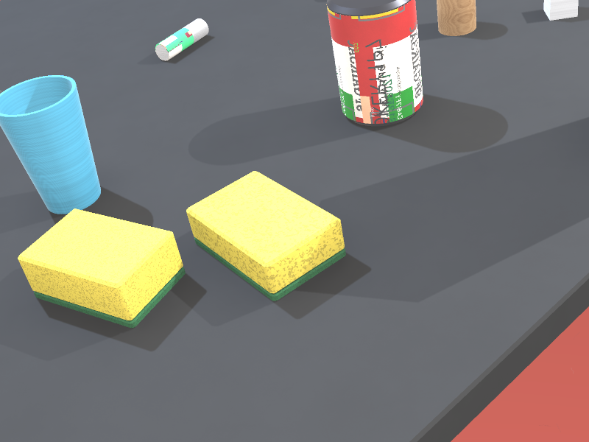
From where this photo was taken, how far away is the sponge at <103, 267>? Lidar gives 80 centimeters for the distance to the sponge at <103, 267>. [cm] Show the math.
Depth ≈ 80.0 cm (your figure)
There's nothing to calculate: the depth is 80.0 cm.
